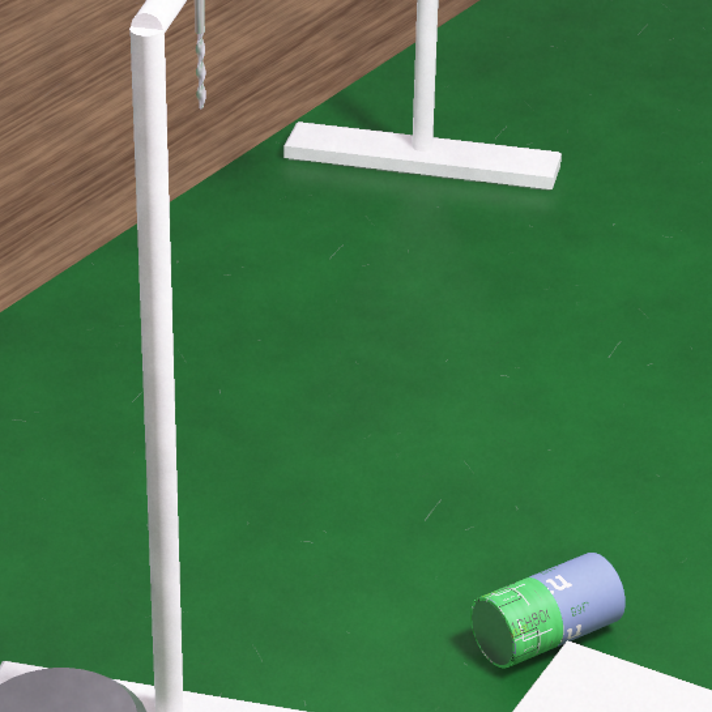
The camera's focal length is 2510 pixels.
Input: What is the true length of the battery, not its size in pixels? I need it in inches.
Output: Roughly 2.7 inches.
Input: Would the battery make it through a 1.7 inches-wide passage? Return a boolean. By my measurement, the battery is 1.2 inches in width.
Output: True
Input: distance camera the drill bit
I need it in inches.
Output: Roughly 35.6 inches.
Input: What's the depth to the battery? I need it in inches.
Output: Roughly 40.4 inches.
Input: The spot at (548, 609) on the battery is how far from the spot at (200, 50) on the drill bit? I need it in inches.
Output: Roughly 11 inches.
